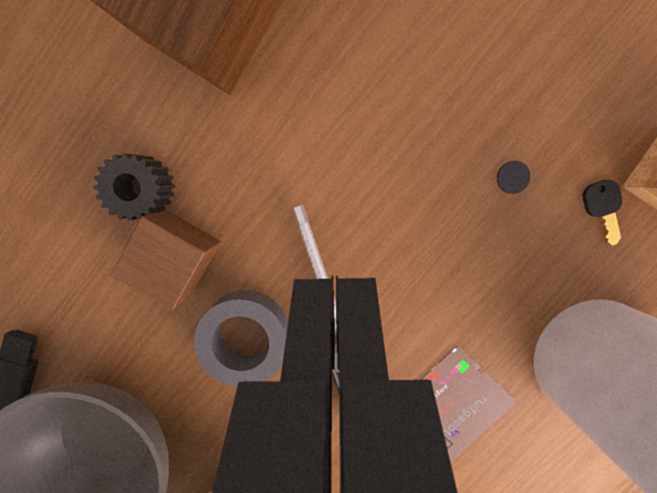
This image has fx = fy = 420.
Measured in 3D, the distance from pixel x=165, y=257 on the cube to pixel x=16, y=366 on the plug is 0.121m.
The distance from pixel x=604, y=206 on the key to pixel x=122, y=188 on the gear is 0.267m.
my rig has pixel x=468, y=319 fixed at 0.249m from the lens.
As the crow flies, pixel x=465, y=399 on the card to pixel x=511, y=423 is 0.034m.
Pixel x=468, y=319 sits 0.249m from the camera.
